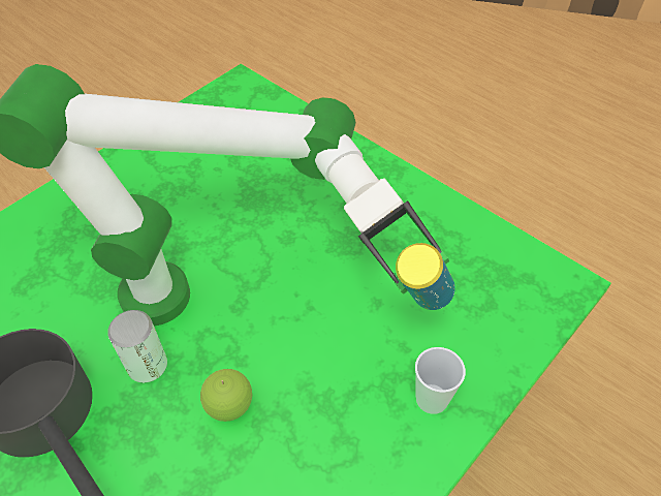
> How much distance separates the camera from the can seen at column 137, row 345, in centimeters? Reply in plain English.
Around 96 cm.
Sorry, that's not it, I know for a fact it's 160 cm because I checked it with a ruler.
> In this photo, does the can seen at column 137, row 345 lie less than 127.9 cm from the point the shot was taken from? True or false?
False.
